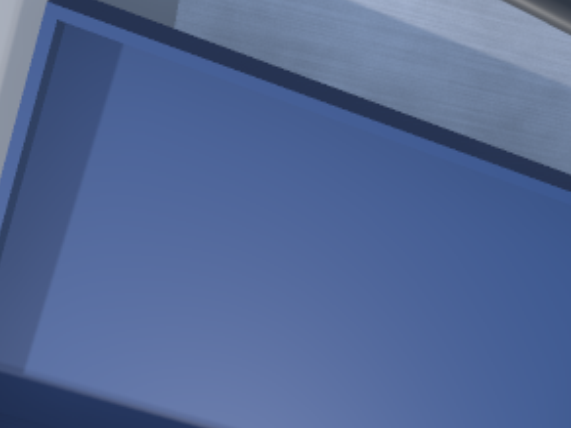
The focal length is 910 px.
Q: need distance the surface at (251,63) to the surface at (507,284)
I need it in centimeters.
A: 15.1 cm
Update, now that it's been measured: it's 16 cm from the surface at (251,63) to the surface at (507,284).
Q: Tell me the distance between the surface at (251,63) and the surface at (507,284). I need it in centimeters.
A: 16 cm
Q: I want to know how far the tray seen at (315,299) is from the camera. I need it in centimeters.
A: 42.7 cm
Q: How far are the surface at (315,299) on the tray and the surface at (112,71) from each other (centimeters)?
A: 13.9 cm
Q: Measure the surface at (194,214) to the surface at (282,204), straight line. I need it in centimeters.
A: 3.9 cm
